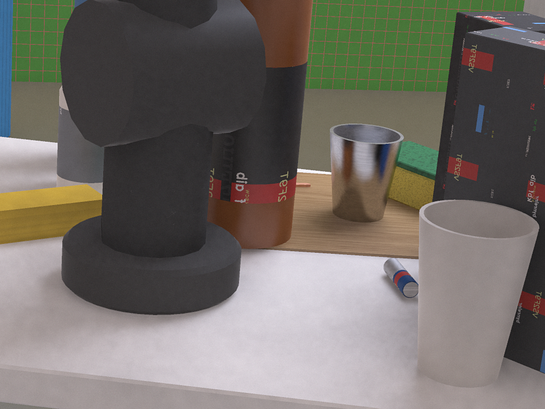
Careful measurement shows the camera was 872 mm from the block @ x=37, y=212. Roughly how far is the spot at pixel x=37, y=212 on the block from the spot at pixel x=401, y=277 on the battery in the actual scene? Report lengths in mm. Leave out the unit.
251
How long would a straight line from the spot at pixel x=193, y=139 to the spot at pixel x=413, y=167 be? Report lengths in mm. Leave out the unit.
279
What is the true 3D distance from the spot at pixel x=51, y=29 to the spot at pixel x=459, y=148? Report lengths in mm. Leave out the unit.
3180
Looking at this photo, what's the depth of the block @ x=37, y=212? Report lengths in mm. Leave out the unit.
872
